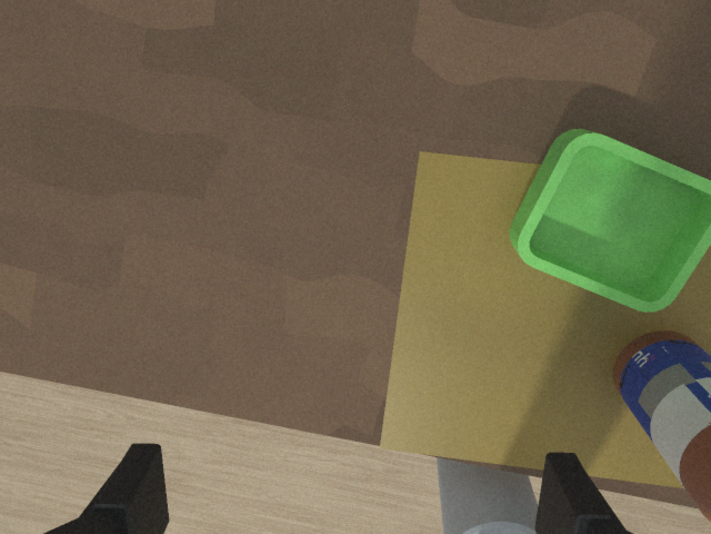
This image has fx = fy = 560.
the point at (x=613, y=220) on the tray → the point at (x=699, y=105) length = 3.5 in.
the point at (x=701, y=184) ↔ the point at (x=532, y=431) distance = 8.7 in.
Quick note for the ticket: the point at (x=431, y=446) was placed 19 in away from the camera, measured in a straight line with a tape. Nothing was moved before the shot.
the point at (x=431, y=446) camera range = 19 in.
